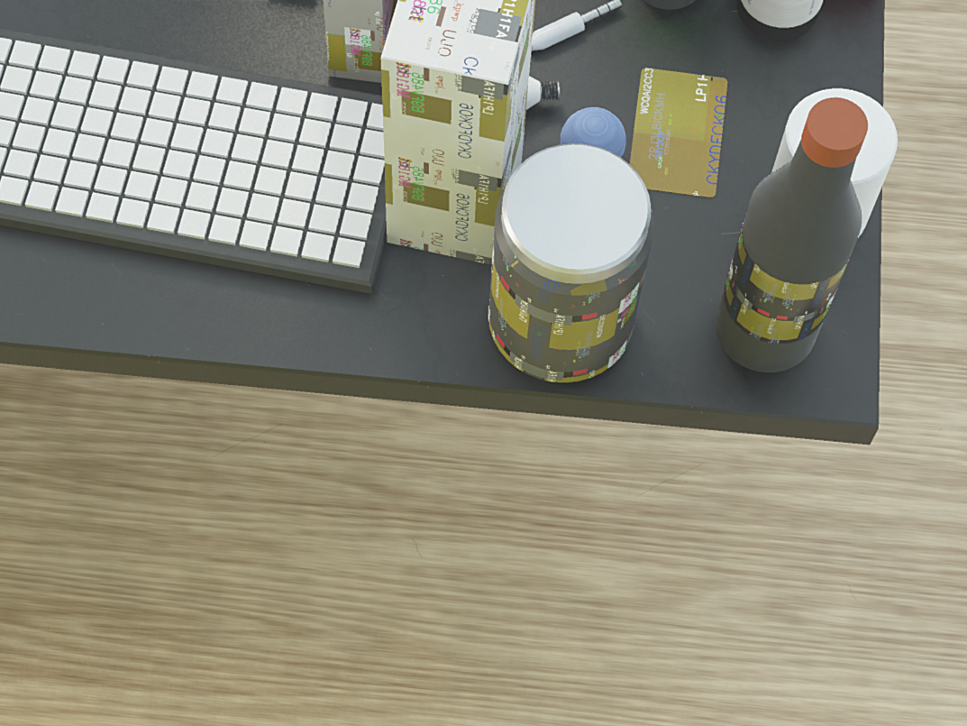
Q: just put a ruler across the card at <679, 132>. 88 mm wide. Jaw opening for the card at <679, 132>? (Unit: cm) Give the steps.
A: Physical span = 8.8 cm (your figure)
There's nothing to calculate: the width is 8.8 cm.
